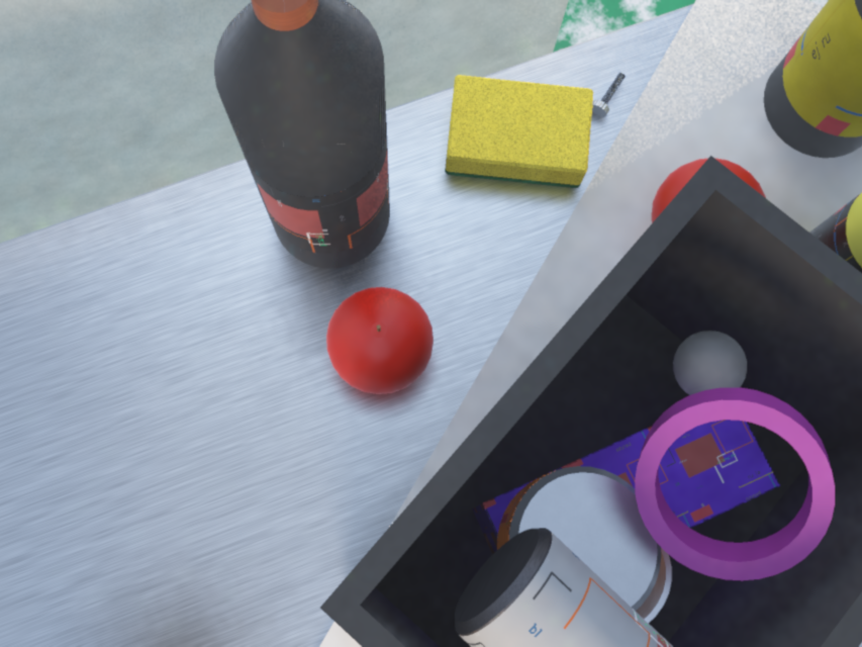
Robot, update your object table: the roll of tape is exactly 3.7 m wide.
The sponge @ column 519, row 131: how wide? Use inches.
4 in
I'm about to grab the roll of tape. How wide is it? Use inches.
It looks closer to 3.7 in, so I'd double-check that 3.7 m.
